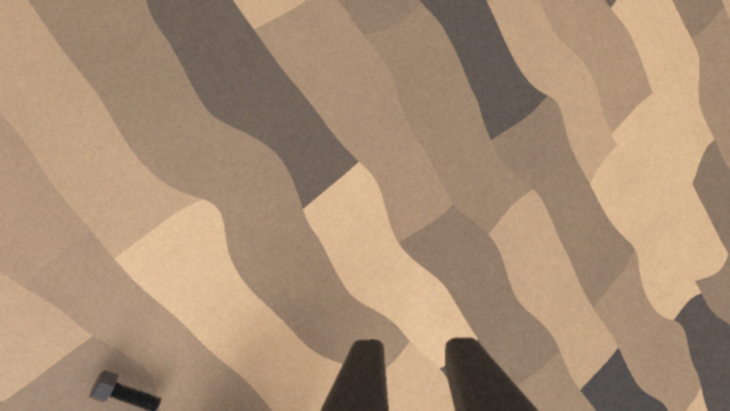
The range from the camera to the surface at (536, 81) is 34.9 centimetres.
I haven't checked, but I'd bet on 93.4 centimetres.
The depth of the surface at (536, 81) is 34.9 centimetres.
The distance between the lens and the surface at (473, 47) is 32.9 centimetres.
